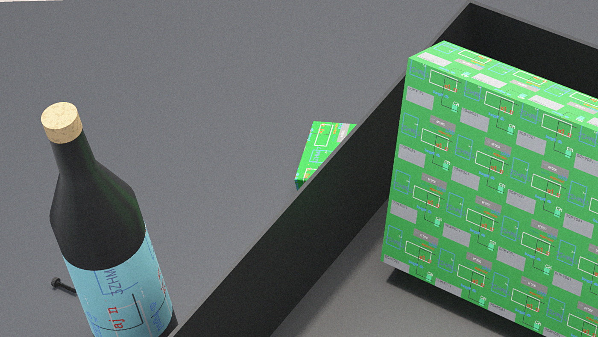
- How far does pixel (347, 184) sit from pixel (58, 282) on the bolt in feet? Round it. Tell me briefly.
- ~1 ft
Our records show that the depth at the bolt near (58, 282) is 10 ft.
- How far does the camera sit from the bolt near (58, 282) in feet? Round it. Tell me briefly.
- From what you told me, 10 ft.
